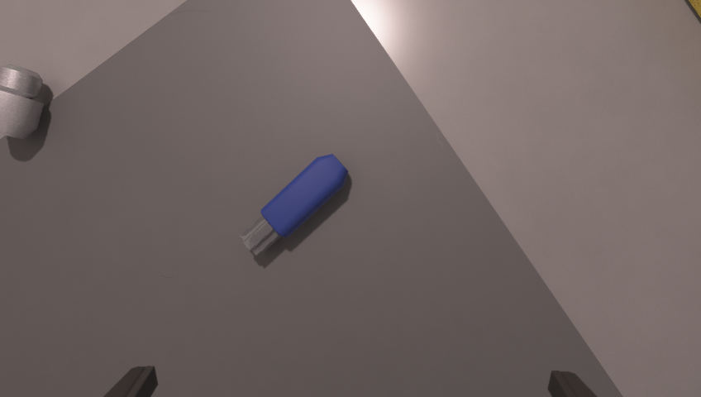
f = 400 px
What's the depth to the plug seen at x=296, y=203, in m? 0.175 m
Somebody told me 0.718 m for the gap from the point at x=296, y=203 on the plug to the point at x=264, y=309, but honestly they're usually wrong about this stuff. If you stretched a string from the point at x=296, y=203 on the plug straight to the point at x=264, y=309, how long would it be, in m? 0.055 m
